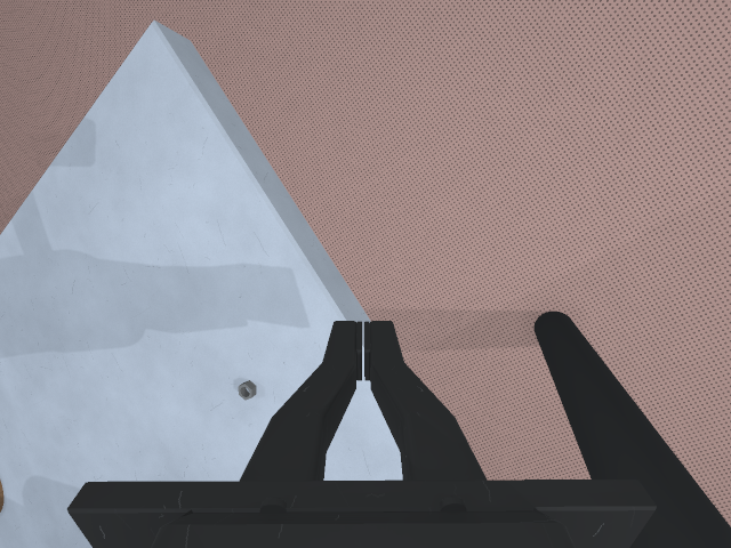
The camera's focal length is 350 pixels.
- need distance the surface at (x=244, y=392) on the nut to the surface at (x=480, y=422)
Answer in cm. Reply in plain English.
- About 92.2 cm, straight-line.
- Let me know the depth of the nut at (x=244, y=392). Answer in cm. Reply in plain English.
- 21.7 cm, roughly.
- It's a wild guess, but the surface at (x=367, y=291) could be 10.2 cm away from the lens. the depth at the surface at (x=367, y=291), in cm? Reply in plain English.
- The depth is 102.2 cm.
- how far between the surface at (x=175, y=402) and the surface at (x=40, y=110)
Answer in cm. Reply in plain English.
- Estimated: 170.4 cm.
